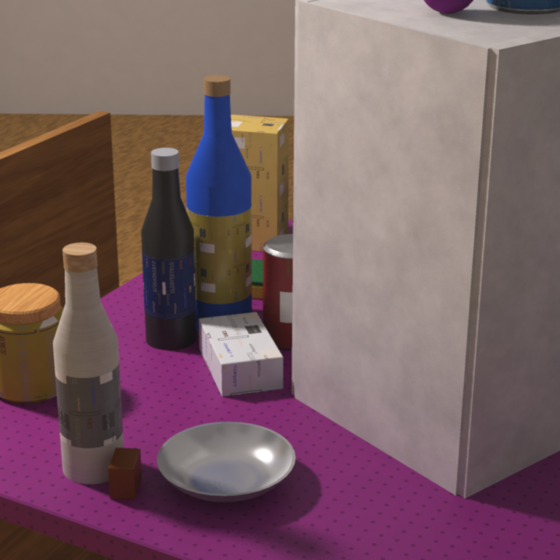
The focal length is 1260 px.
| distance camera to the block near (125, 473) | 1167 millimetres |
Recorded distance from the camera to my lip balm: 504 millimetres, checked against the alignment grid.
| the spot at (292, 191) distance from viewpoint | 3975 millimetres |
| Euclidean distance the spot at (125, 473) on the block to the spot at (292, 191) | 2851 millimetres |
